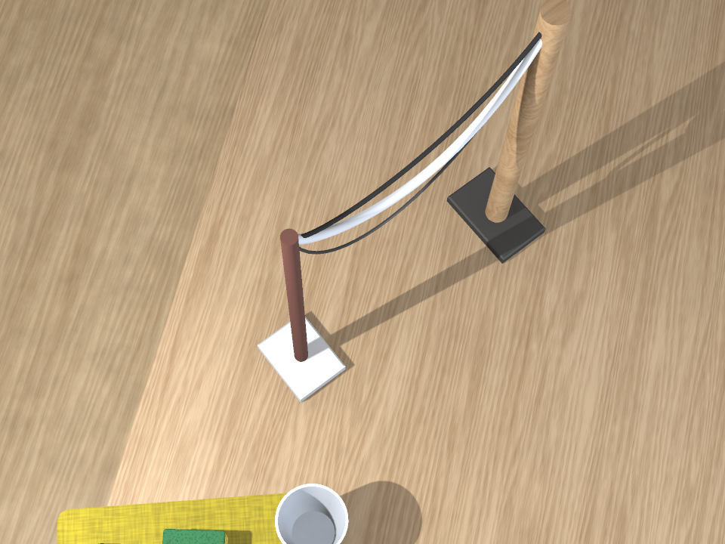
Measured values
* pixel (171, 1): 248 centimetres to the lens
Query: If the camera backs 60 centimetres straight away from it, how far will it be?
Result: 308 centimetres
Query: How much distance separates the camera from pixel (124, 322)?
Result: approximately 222 centimetres
